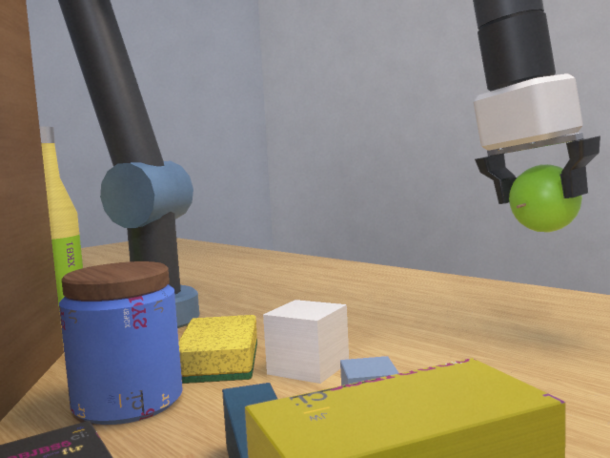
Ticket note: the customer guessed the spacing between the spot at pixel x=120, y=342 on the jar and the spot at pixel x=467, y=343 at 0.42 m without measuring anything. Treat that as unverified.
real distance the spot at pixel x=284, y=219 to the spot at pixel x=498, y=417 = 3.667 m
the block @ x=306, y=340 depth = 0.487 m
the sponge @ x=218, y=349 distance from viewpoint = 0.498 m
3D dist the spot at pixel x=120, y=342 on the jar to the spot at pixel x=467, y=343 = 0.325 m
